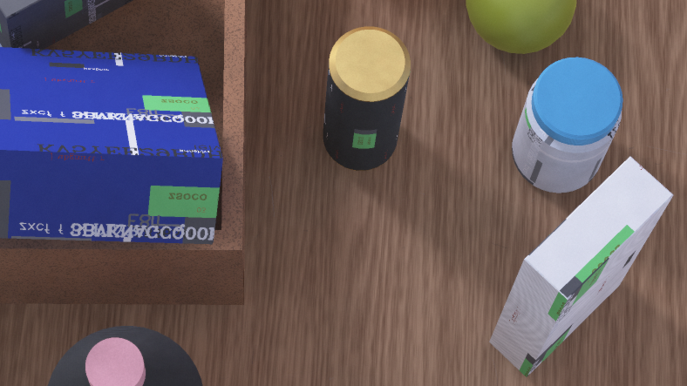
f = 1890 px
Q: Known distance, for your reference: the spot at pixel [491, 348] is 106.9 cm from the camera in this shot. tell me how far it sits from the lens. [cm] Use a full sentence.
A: The spot at pixel [491, 348] has a depth from the camera of 106.9 cm.
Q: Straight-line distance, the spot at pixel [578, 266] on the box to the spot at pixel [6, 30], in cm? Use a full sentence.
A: The straight-line distance between the spot at pixel [578, 266] on the box and the spot at pixel [6, 30] is 34.5 cm.
